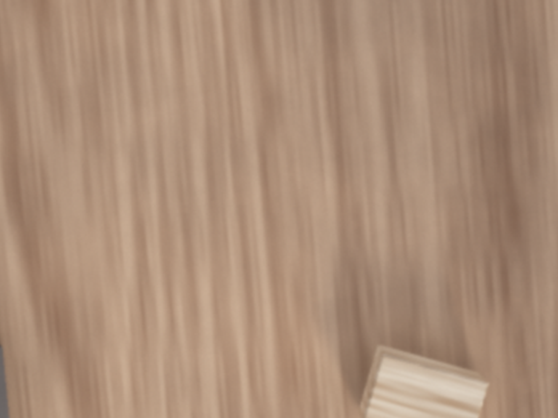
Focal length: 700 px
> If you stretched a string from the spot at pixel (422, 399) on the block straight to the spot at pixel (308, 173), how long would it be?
88 millimeters
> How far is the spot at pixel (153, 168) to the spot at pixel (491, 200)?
121 millimeters
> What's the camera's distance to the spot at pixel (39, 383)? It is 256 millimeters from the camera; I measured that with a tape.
256 millimeters
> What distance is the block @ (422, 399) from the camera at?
229 millimeters
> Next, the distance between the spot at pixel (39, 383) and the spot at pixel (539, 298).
181 millimeters
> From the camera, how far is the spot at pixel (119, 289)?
255 millimeters
